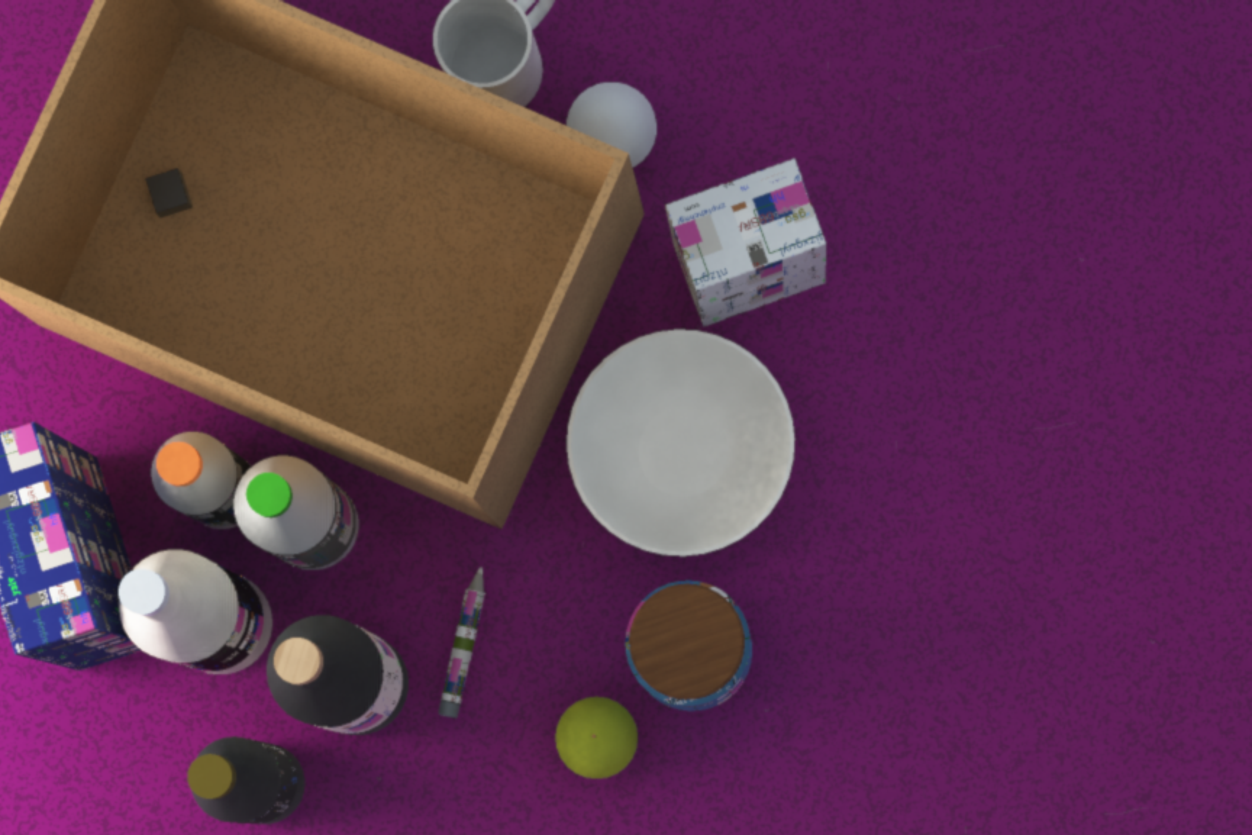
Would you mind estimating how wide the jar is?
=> 0.09 meters
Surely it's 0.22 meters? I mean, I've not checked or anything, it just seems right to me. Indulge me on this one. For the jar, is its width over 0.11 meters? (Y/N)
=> N
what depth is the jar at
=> 2.39 meters
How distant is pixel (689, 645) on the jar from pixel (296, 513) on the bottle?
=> 0.29 meters
